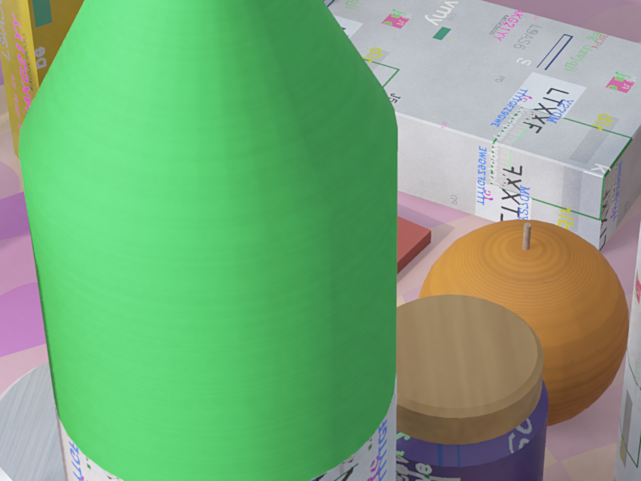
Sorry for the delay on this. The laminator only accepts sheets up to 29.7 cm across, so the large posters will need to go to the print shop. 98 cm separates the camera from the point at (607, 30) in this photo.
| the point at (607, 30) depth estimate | 98 cm |
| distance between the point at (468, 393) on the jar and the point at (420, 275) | 20.8 cm |
